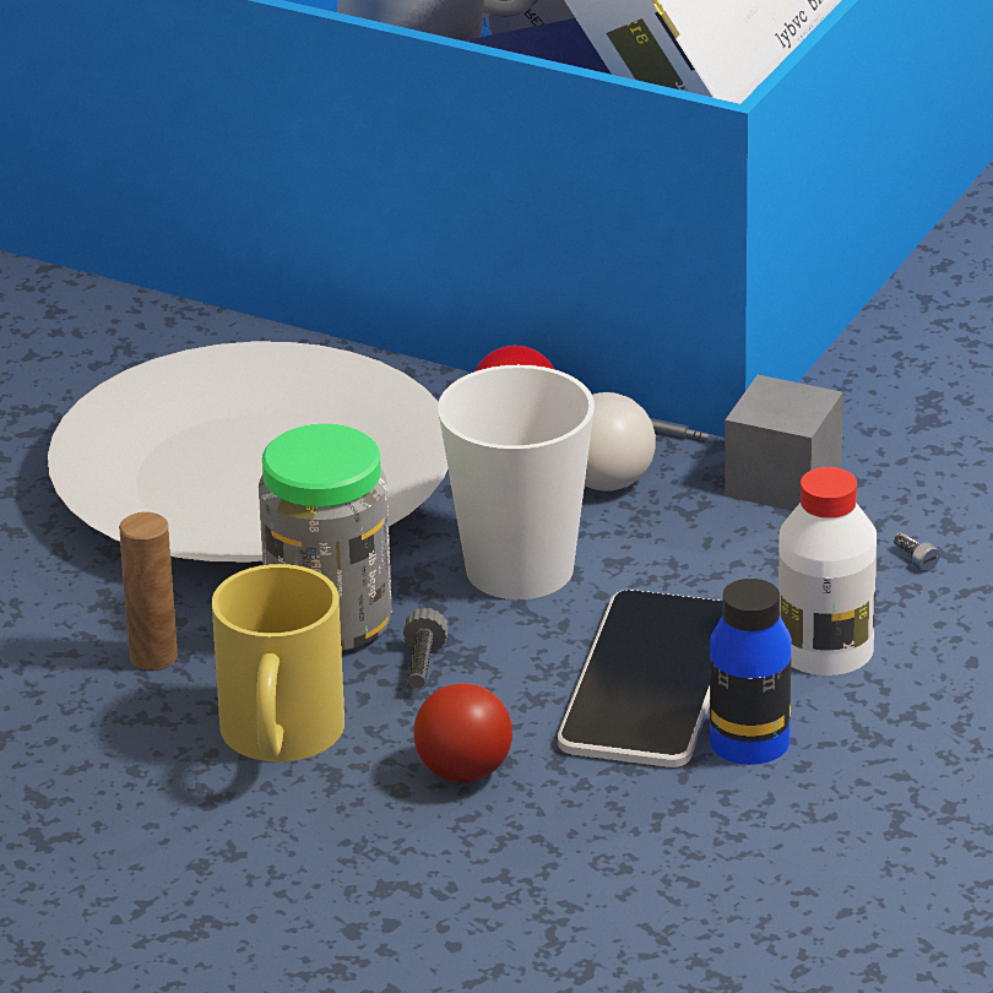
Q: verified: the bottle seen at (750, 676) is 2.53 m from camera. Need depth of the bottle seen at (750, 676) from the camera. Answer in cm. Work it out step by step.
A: Distance = 253.0 cm, as given
No estimate is needed, so the answer is 253.0 cm.
